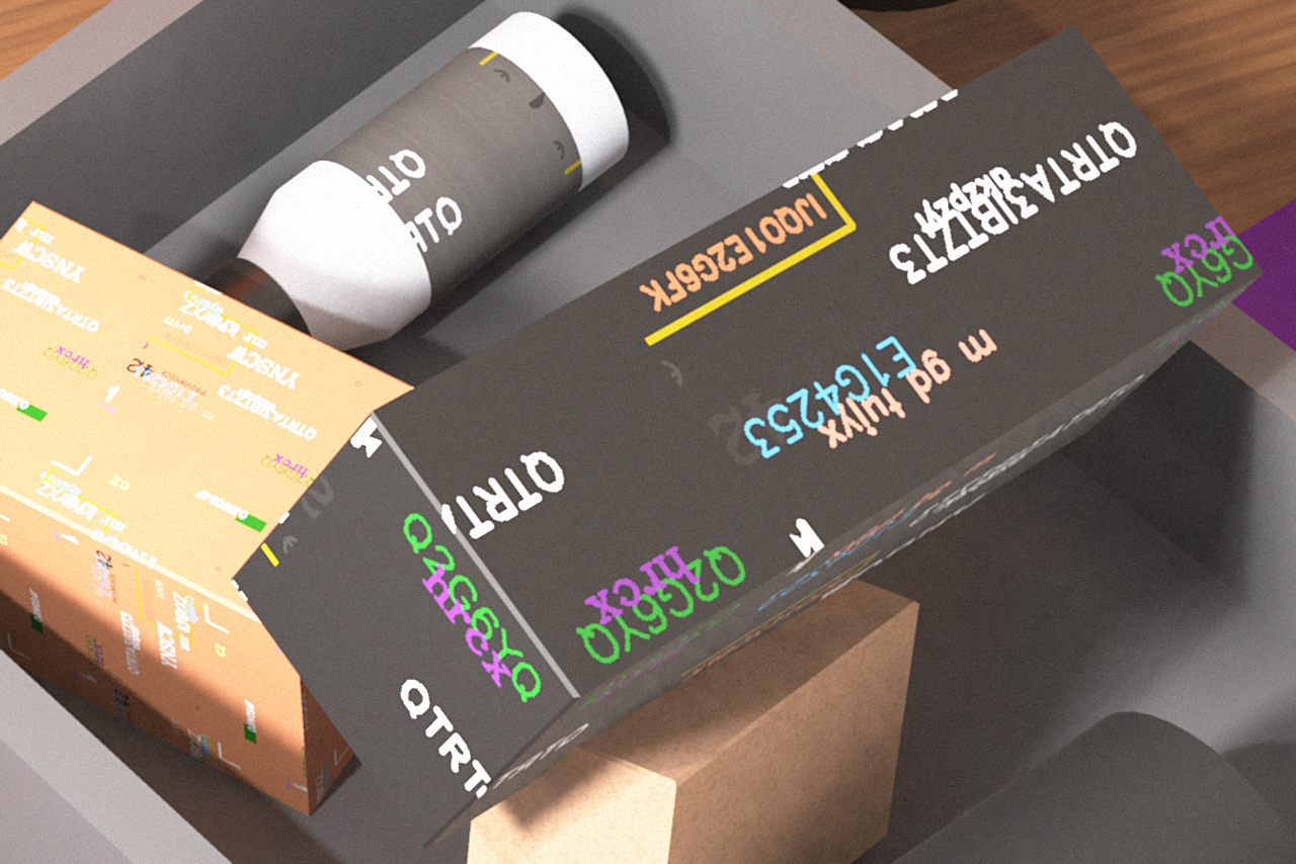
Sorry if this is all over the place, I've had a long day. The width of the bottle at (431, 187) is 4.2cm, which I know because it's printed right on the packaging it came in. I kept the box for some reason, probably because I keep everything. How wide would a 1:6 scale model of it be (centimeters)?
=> 0.7cm.
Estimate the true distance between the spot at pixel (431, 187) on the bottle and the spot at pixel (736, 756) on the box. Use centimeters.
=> About 19.7cm.
